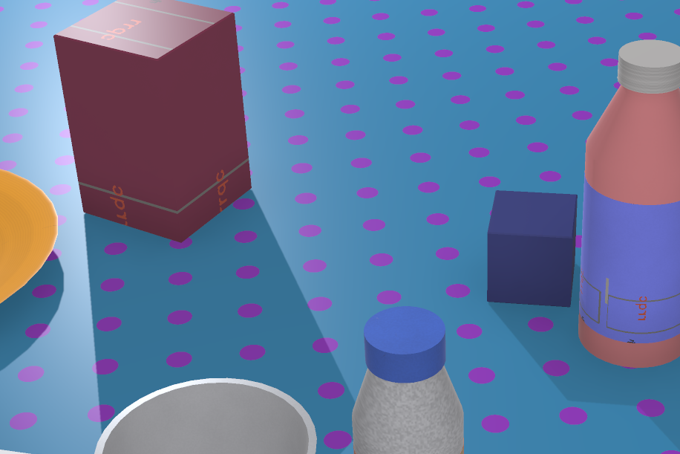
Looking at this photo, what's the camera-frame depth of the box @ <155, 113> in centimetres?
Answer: I'd say 78.7 centimetres.
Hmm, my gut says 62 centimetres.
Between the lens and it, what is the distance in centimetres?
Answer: Depth: 78.7 centimetres.
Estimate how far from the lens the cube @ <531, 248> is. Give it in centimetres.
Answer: Somewhere near 73.8 centimetres.
